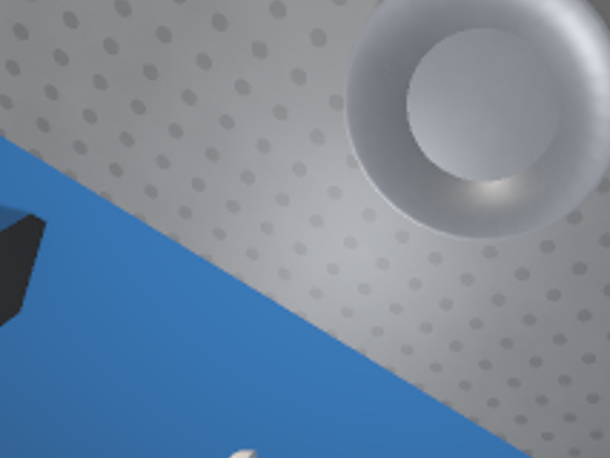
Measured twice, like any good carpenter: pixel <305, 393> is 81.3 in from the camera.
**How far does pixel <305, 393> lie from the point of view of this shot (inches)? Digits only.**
81.3

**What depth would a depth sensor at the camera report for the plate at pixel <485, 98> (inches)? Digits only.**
14.1

